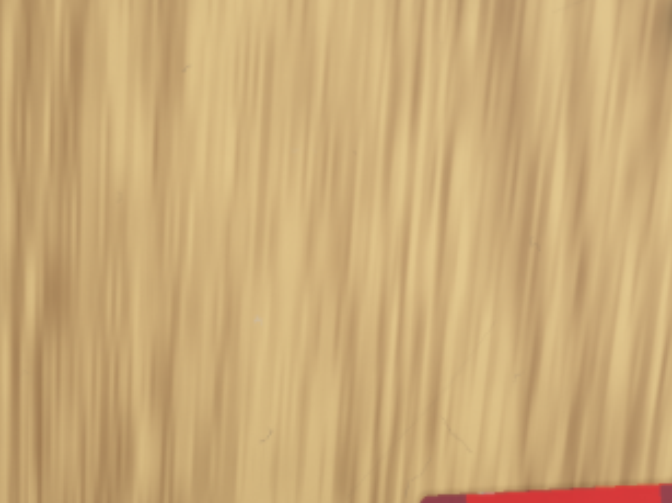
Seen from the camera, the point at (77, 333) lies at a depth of 25.3cm.
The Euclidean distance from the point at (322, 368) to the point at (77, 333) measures 6.5cm.
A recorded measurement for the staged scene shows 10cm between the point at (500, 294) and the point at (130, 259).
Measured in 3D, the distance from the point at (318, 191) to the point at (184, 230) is 3.8cm.
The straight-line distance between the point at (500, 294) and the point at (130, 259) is 10cm.
